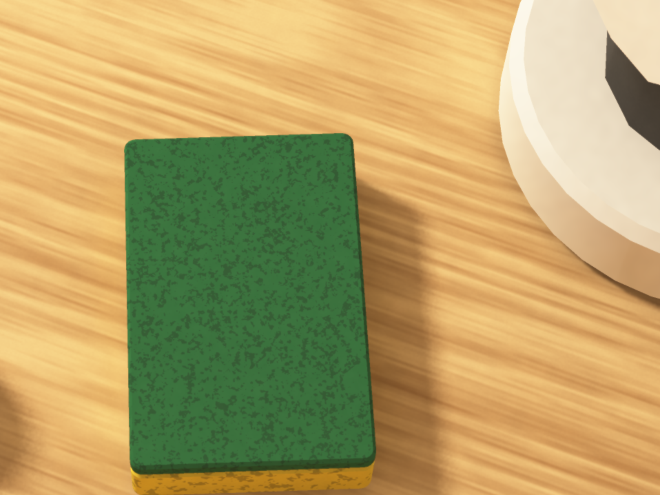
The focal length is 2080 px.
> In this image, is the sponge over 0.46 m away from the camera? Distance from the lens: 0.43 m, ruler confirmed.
Nope.
